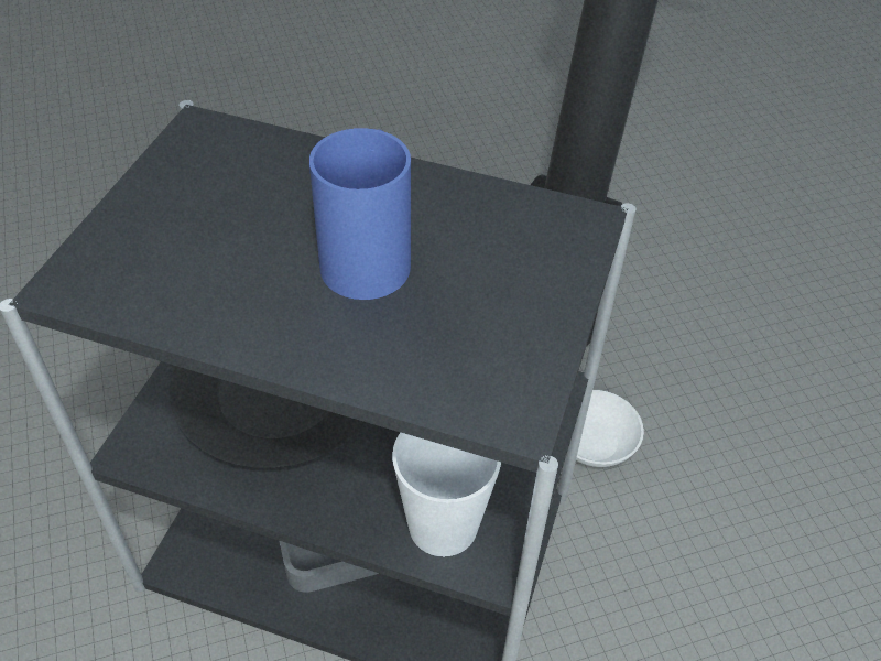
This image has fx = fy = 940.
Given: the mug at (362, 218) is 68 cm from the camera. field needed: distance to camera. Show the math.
Depth: about 68.0 cm (given)
Answer: 68.0 cm
